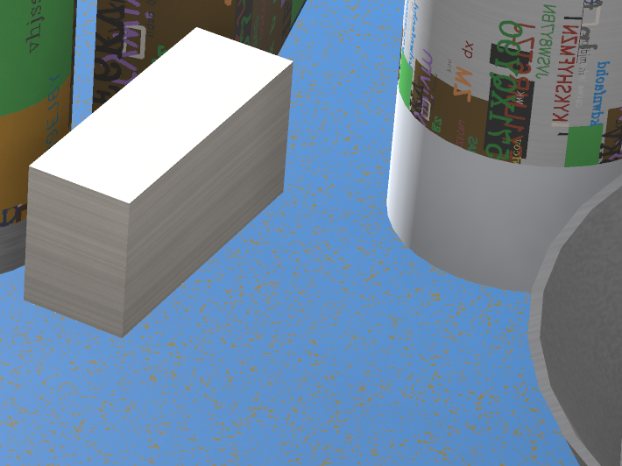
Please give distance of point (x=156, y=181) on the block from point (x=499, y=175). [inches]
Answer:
3.6 inches
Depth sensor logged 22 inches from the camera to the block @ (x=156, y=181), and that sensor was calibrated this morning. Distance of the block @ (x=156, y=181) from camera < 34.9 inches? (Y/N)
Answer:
Y
